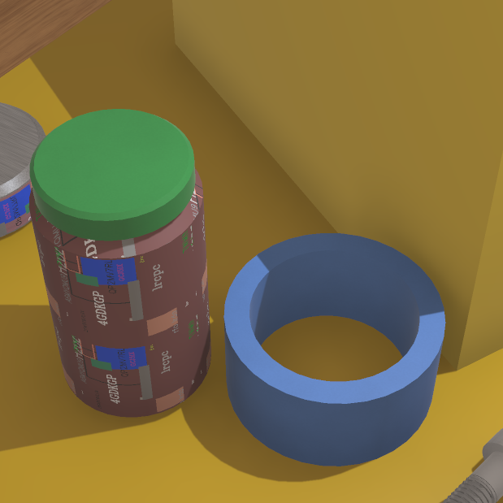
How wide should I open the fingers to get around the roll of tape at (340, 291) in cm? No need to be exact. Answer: ~9 centimetres.
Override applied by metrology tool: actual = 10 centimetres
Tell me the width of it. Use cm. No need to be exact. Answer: 10 centimetres.
